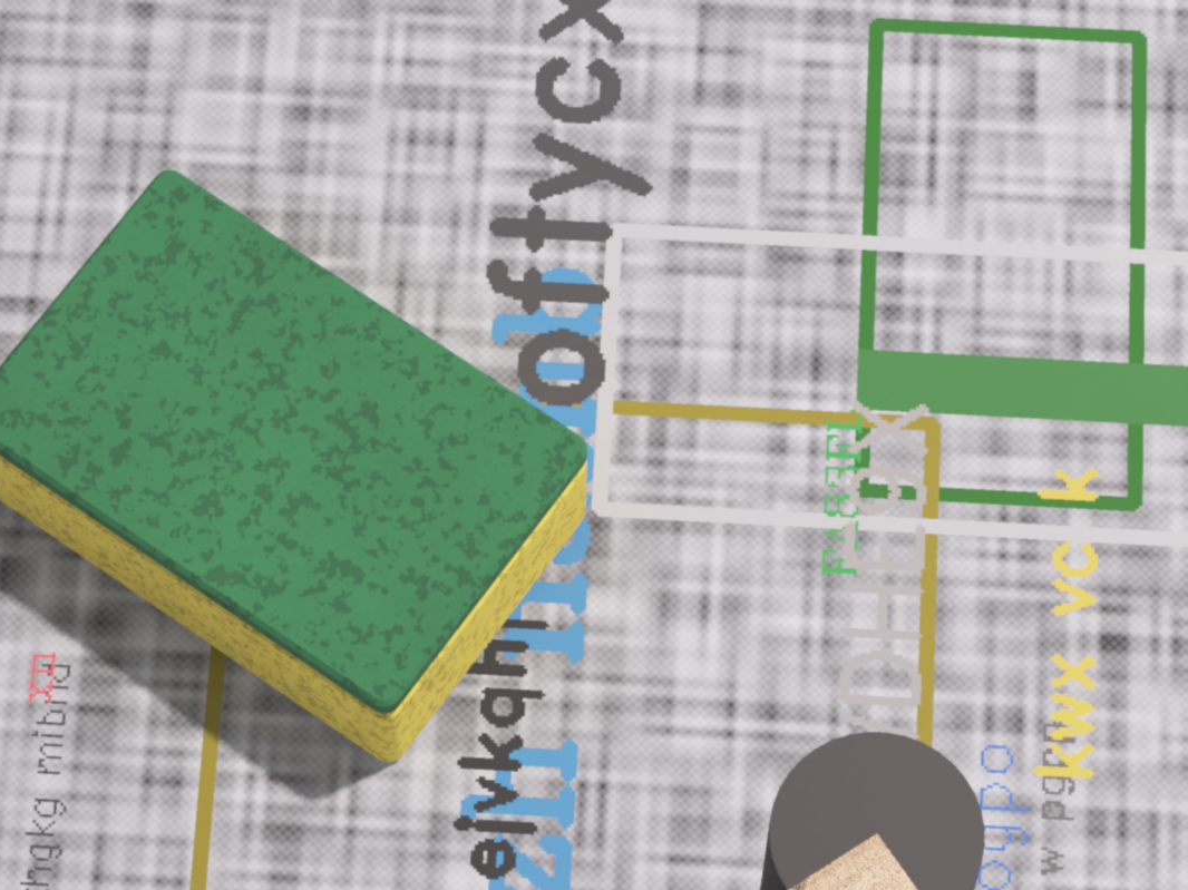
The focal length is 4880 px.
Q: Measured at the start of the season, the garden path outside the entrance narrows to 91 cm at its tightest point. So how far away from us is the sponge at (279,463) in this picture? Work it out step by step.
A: Physical span ≈ 11.2 cm
Endpoints: (50, 304), (508, 617)
Span in the image = √((508 − 50)² + (617 − 304)²) = 555 px
Distance from the camera = focal length × physical span / span in the image = 4880 × 11.2 / 555 = 98.5 cm
